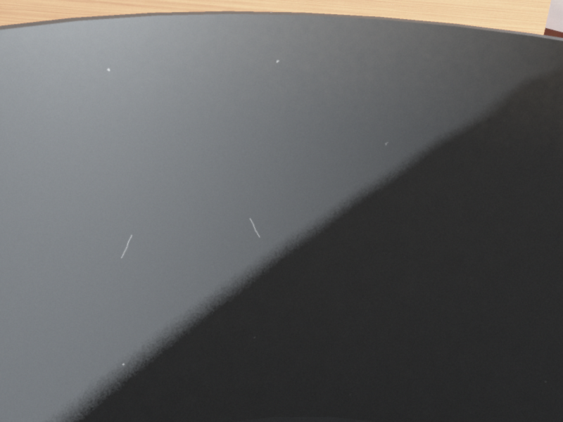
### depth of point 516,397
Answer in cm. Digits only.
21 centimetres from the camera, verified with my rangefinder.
21

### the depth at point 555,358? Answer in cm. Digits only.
20.1

